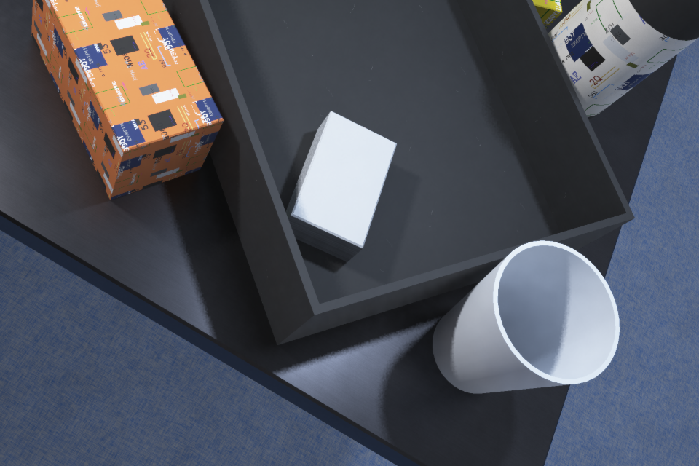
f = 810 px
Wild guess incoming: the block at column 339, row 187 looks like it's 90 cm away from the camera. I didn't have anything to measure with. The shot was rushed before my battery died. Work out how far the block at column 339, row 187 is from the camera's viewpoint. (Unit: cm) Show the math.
Actual span ~ 9.2 cm
Opposite edges: (317, 247), (363, 127)
Span in the image = sqrt((363 - 317)**2 + (247 - 127)**2) = 129 px
Distance from the camera = focal length * actual span / span in the image = 810 * 9.2 / 129 = 57.8 cm
